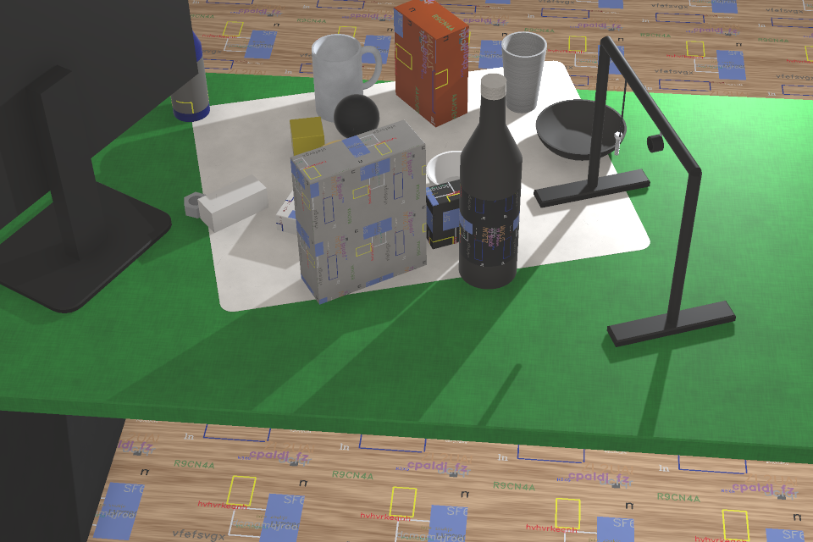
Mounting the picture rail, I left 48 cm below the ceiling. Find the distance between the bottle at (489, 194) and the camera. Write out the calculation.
Real span ~ 7.4 cm
Edges: (459, 180), (520, 181)
Span in pixels = sqrt((520 - 459)**2 + (181 - 180)**2) = 61 px
Focal length ~ 1420 px
Depth = focal length * real span / span in pixels = 1420 * 7.4 / 61 = 172.3 cm
